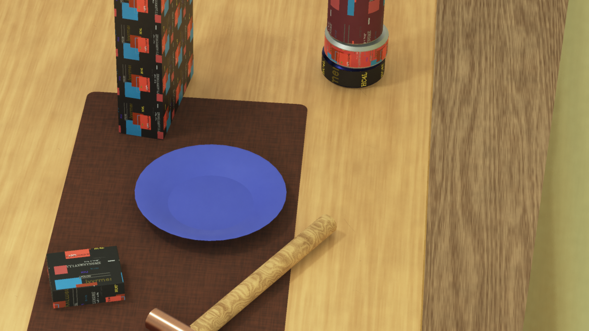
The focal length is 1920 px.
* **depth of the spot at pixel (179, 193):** 7.8 ft
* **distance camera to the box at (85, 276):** 7.3 ft
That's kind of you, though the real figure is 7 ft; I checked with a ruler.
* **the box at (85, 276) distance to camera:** 7 ft
